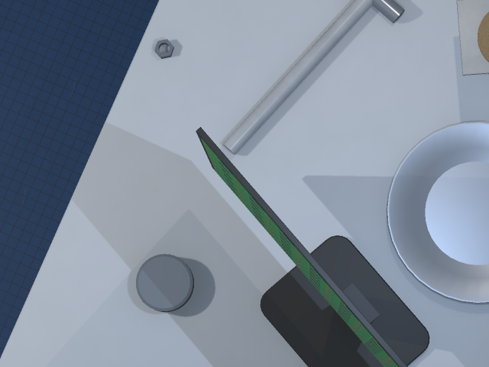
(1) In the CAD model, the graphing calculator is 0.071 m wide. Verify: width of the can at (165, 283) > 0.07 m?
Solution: Yes
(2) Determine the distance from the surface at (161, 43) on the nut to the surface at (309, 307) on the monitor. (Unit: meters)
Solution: Somewhere around 0.46 m.
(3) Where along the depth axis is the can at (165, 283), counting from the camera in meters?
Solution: Close to 2.5 m.
